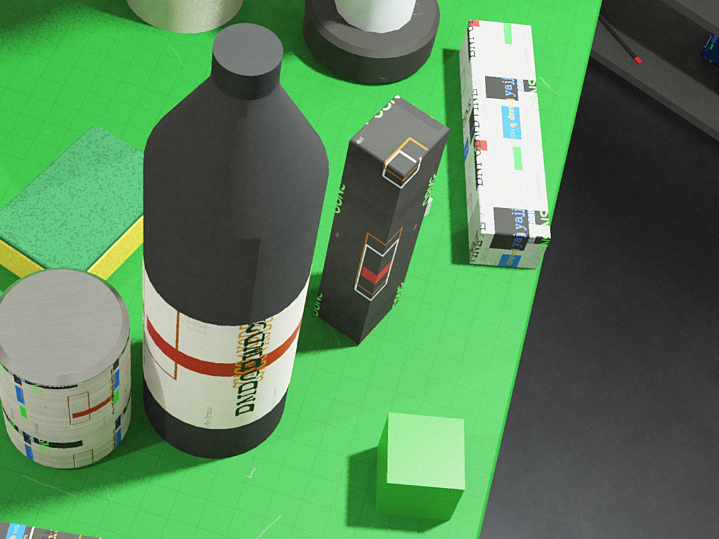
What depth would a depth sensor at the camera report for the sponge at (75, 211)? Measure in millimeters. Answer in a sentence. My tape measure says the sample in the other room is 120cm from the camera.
It's roughly 838 millimeters from the lens.
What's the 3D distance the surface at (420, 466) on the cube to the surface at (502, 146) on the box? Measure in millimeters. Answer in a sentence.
That's roughly 256 millimeters.
